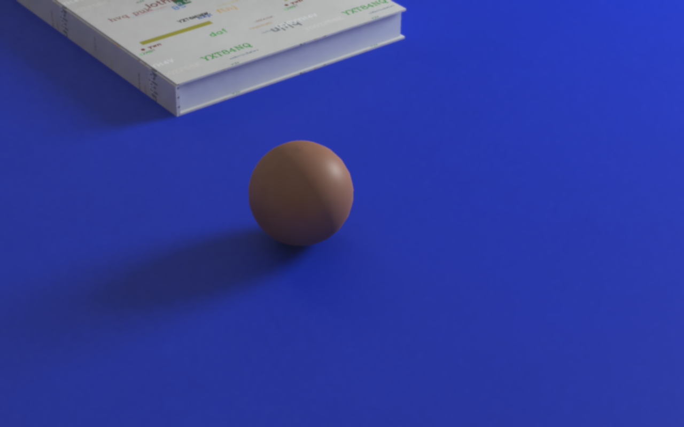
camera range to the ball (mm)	574
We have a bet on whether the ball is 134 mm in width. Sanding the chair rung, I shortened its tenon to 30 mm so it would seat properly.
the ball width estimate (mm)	42
